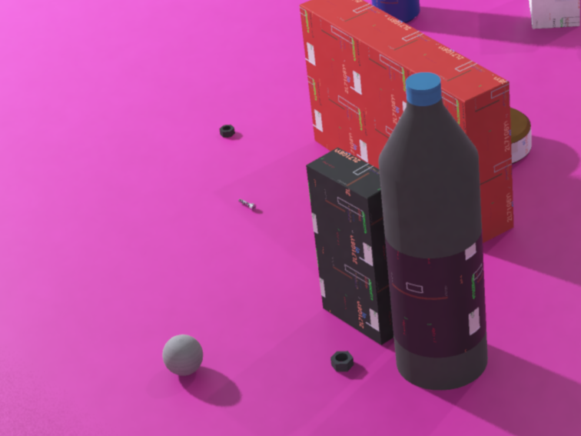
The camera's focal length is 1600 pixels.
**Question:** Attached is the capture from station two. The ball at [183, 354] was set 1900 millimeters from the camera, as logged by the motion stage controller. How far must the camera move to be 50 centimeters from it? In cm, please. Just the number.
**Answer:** 140

